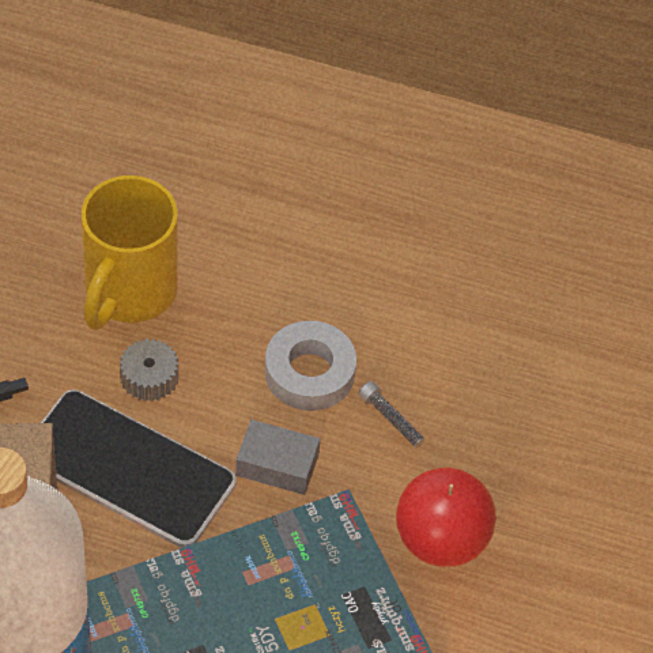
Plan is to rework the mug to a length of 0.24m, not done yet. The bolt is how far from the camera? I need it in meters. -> 1.75m
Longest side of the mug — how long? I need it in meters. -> 0.11m
